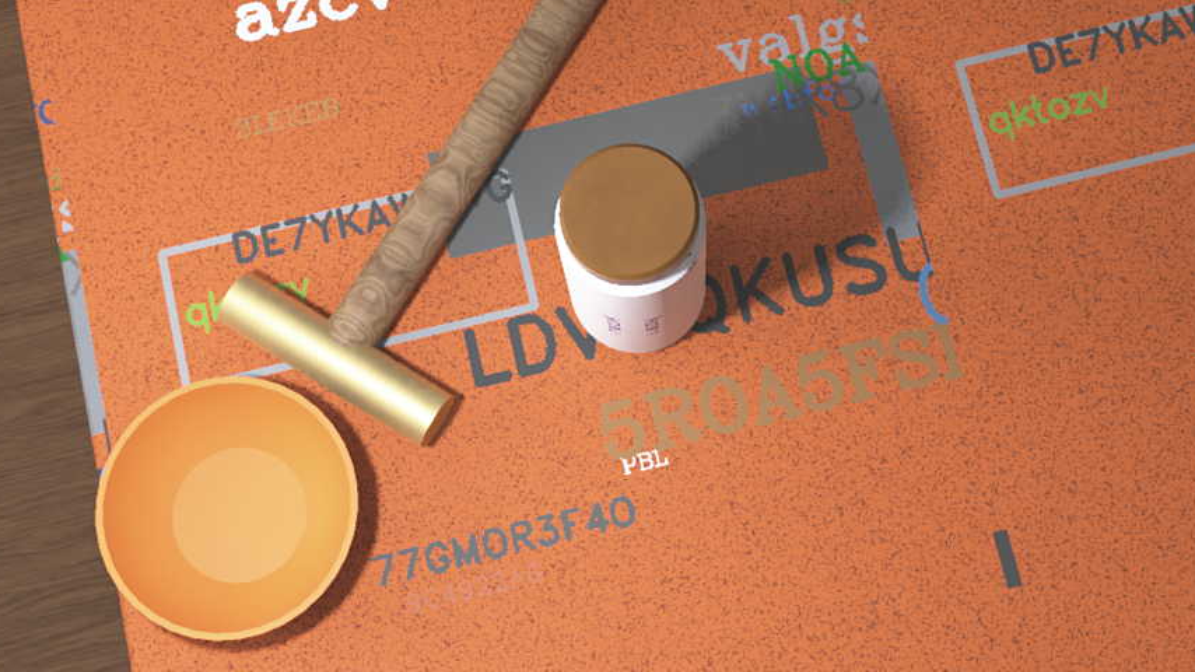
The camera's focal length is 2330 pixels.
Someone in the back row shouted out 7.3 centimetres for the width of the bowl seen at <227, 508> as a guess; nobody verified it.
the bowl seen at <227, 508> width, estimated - 11.3 centimetres
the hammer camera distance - 105.8 centimetres
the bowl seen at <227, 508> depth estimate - 104 centimetres
